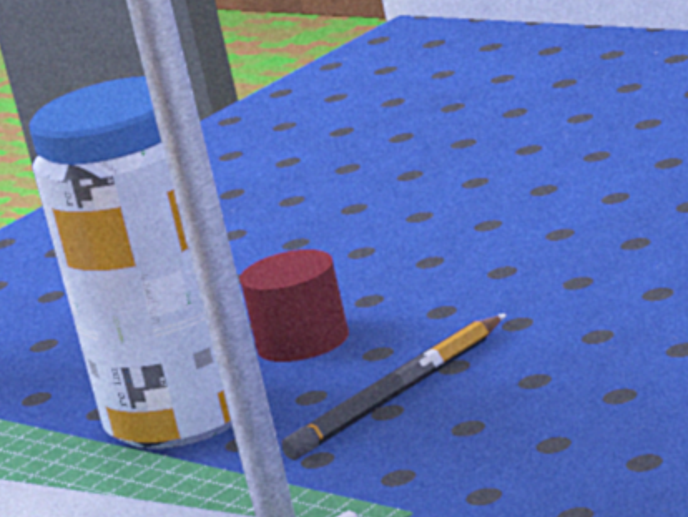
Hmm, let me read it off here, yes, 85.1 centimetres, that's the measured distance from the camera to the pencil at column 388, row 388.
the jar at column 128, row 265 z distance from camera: 82.7 centimetres
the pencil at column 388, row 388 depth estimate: 85.1 centimetres
